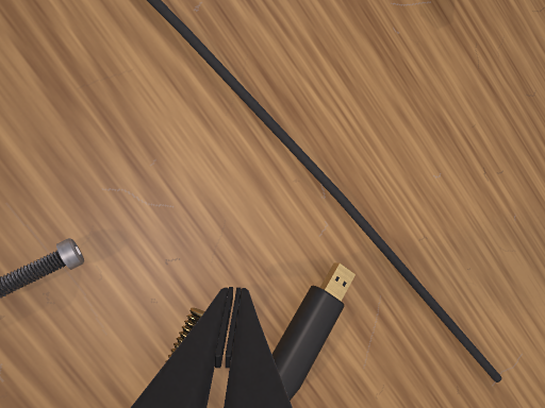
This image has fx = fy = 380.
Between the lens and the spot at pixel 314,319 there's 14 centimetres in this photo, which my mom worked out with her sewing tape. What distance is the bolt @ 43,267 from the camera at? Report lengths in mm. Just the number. 119
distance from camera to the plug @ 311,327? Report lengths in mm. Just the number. 139
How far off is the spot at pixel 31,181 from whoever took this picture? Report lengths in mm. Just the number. 126
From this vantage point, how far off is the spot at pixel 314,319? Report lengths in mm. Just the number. 140
